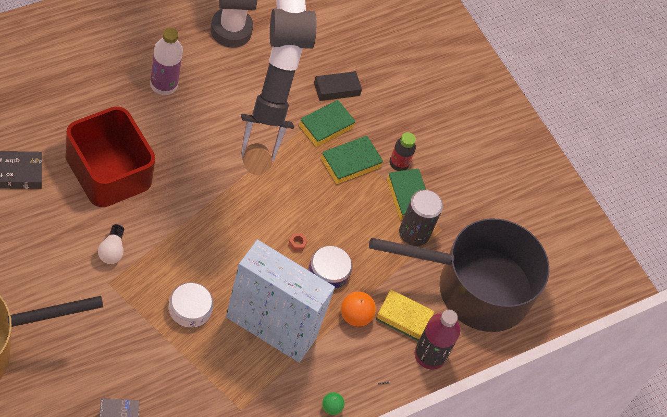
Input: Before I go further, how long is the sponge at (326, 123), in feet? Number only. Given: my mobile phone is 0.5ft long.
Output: 0.3
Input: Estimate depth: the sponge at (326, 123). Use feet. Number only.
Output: 10.7
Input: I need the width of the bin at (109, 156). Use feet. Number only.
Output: 0.5
